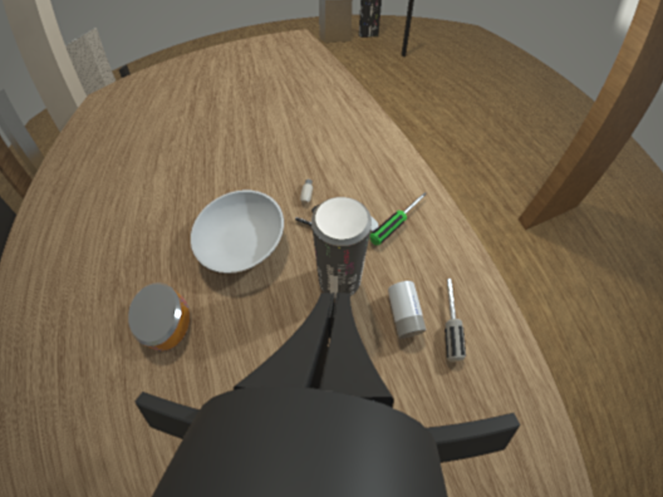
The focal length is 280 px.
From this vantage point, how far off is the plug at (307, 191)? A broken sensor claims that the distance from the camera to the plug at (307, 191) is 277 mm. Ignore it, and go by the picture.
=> 412 mm
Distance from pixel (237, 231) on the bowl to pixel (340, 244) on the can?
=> 217 mm
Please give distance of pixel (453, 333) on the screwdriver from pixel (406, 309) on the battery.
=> 66 mm
